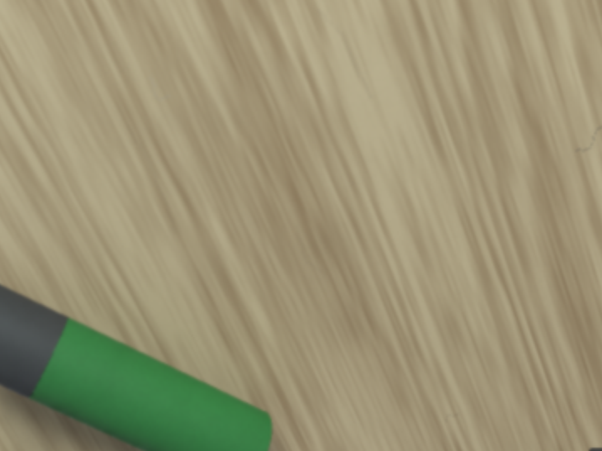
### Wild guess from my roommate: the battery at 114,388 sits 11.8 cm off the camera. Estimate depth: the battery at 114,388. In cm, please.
9.1

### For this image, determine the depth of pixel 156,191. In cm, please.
9.9

